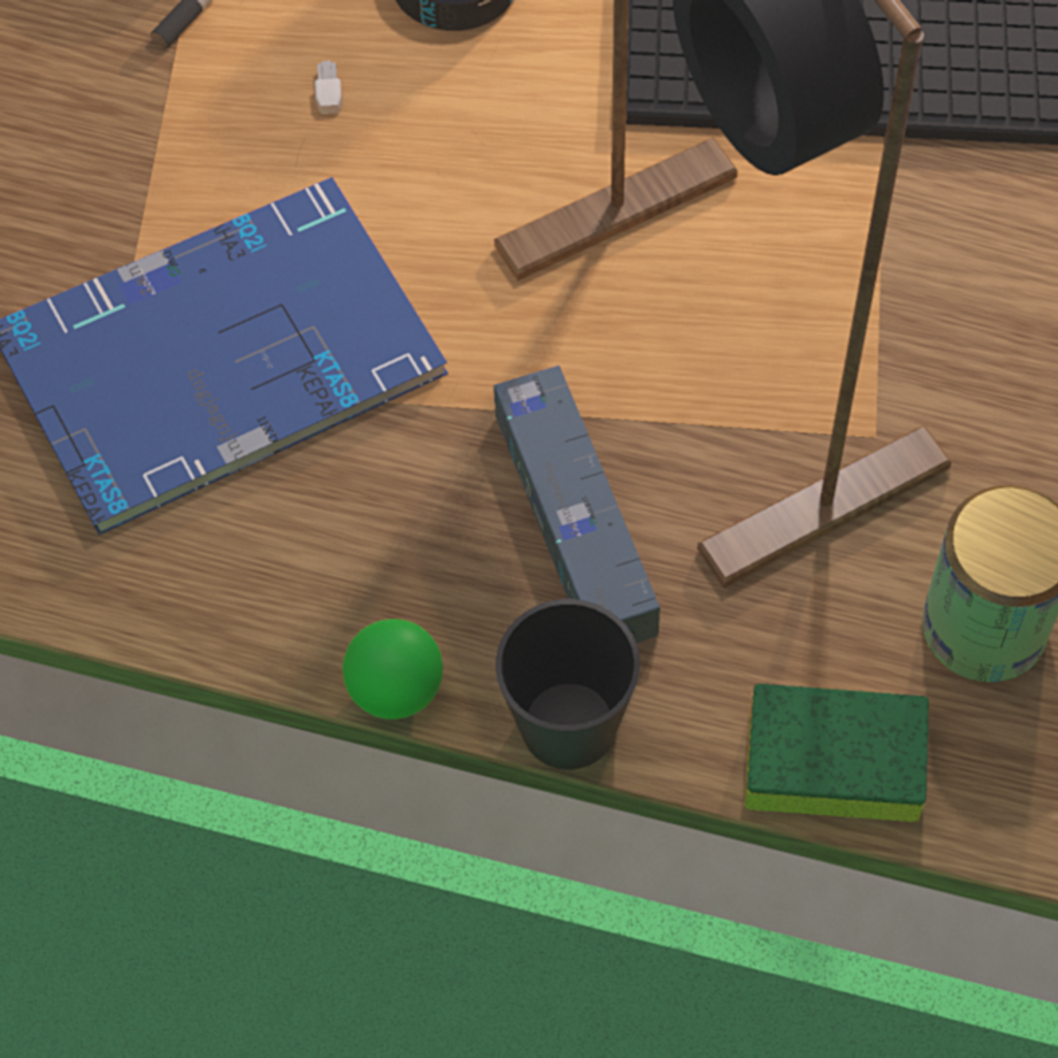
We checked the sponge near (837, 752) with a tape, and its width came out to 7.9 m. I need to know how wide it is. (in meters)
About 0.07 m, going by the photo. Is 7.9 m a typo?
